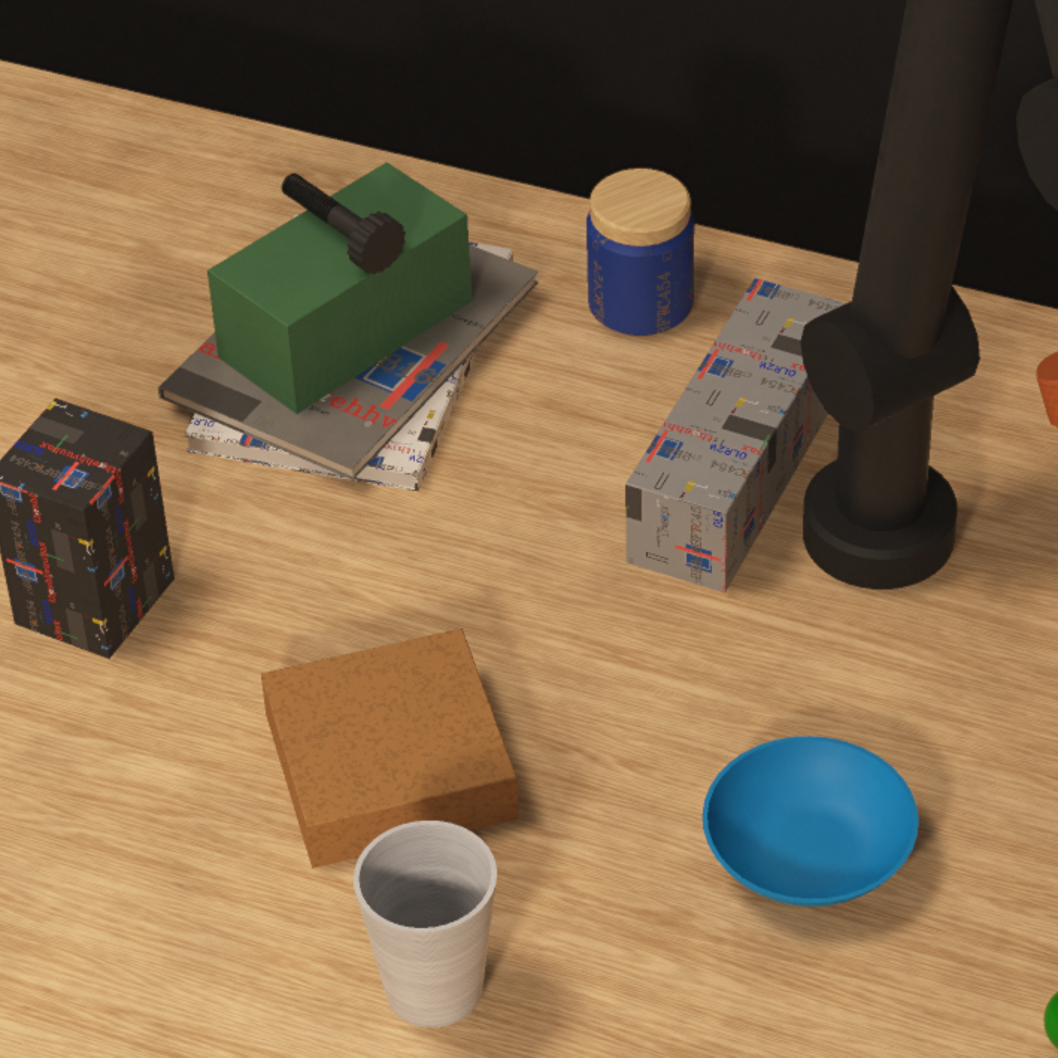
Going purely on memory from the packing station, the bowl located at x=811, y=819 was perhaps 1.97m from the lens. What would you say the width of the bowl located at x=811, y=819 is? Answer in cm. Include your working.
Depth ≈ 192.0 cm
Edge pixels: (705, 831), (917, 810)
Apparent span = √((917 − 705)² + (831 − 810)²) = 213 px
Focal length ≈ 3340 px
Actual span = depth × apparent span / focal length = 192.0 × 213 / 3340 = 12.2 cm
